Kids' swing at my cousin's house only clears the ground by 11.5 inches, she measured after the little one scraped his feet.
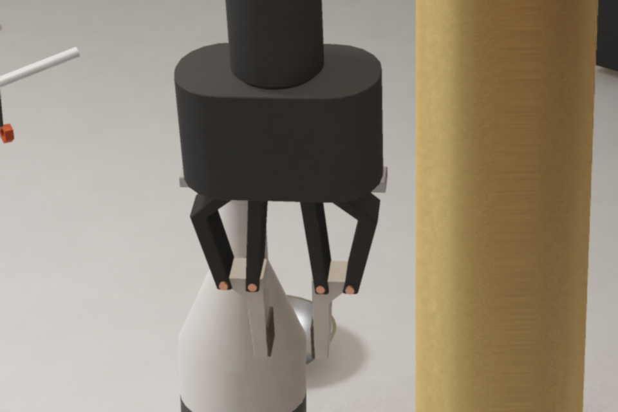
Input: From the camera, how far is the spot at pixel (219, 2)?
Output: approximately 83 inches
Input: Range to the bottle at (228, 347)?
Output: approximately 35.4 inches
